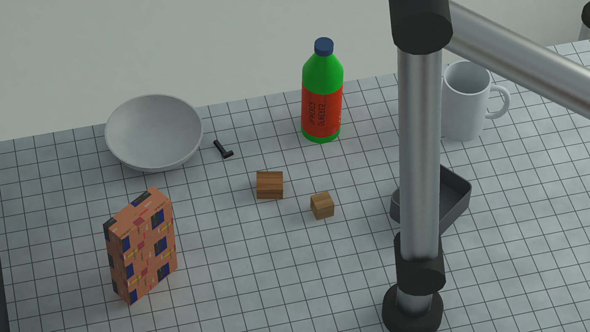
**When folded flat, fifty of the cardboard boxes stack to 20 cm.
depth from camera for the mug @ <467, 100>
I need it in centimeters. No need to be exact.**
216 cm

